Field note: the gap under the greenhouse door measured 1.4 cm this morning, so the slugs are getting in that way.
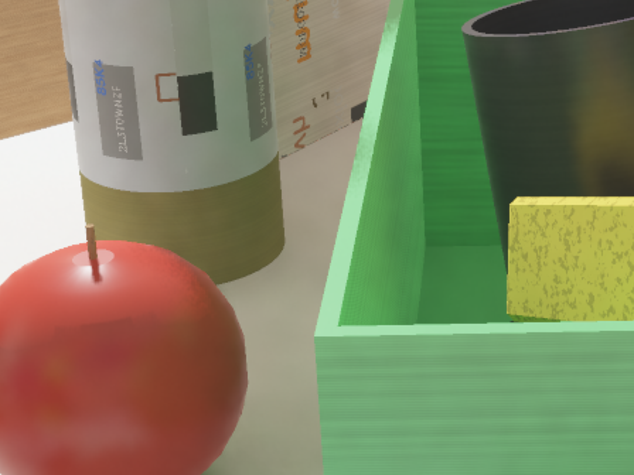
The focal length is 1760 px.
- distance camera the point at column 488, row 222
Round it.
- 68 cm
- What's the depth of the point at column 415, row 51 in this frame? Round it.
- 64 cm
